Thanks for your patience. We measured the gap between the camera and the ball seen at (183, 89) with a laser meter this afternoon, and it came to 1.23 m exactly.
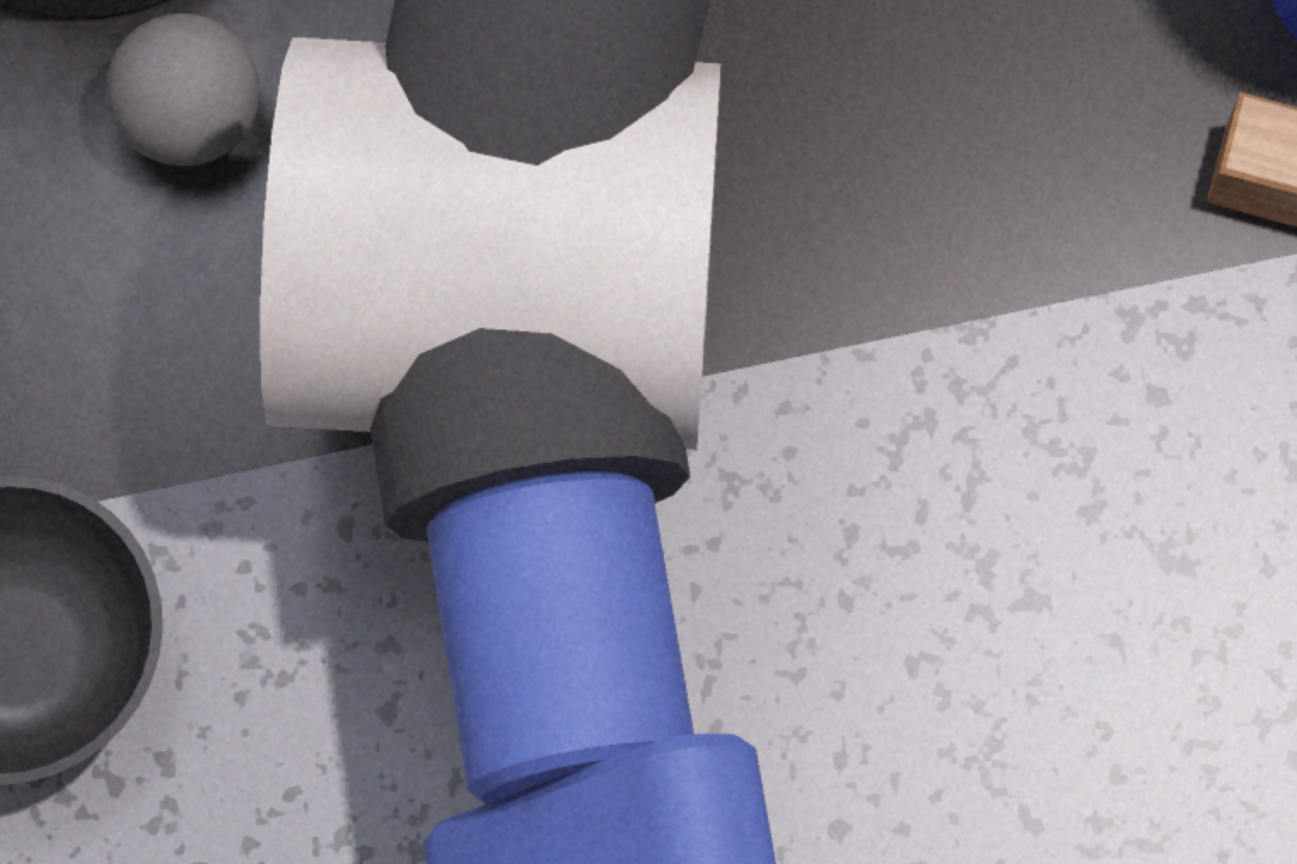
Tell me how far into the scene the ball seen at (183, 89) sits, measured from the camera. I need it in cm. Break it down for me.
Depth = 123.0 cm, as given
No estimate is needed, so the answer is 123.0 cm.
